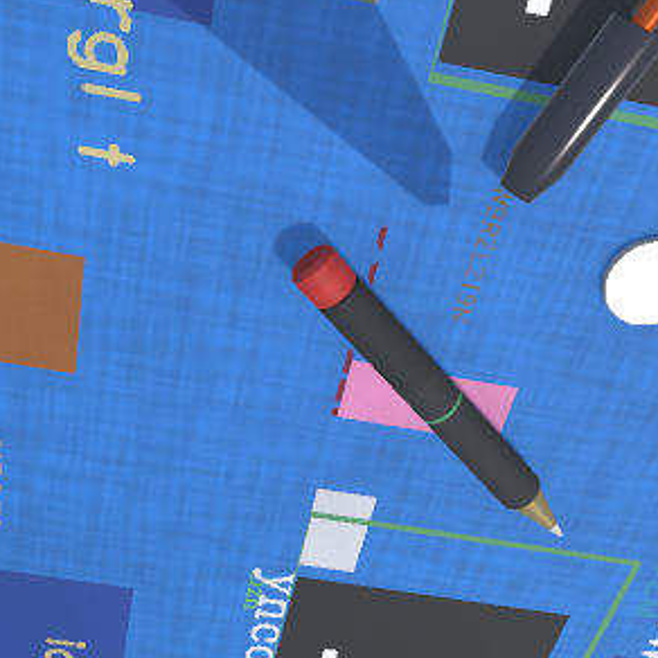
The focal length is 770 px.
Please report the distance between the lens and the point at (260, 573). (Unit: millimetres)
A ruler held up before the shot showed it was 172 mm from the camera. 172 mm
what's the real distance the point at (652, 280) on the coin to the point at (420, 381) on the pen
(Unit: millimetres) 44 mm
